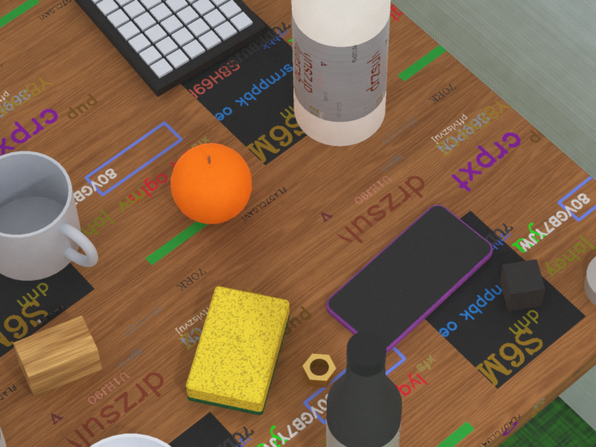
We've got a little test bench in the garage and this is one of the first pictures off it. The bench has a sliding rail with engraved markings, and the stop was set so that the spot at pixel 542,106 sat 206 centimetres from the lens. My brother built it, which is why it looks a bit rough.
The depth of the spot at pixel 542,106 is 206 centimetres.
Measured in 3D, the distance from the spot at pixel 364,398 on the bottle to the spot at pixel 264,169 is 38 centimetres.
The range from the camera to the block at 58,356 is 162 centimetres.
